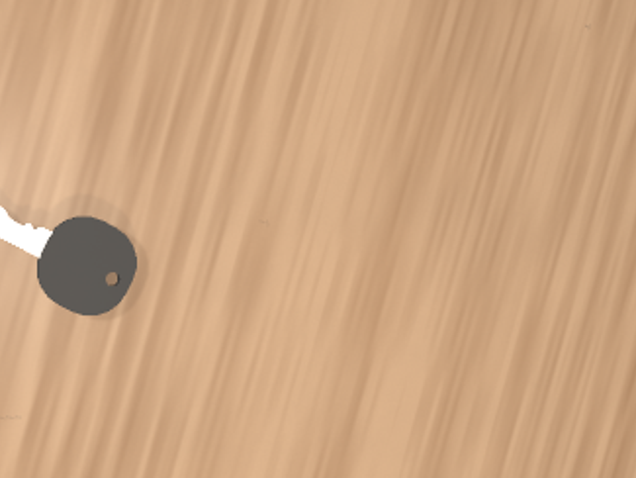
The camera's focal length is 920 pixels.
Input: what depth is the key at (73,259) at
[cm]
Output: 24.8
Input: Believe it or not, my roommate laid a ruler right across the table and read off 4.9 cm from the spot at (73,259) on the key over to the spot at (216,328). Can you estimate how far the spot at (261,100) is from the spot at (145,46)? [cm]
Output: 3.9
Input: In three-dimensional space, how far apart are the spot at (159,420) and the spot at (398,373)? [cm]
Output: 8
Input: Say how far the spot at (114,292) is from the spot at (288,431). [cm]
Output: 7.2
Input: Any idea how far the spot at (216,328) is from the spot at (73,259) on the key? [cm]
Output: 4.9
